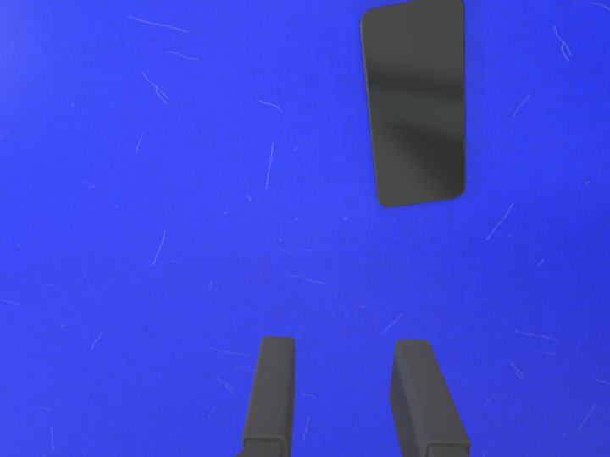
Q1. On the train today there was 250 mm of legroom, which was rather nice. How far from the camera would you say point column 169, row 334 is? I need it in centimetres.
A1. Approximately 42.9 centimetres

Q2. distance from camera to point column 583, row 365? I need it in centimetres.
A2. Approximately 42.4 centimetres

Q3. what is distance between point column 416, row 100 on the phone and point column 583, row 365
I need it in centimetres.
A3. Approximately 34.3 centimetres

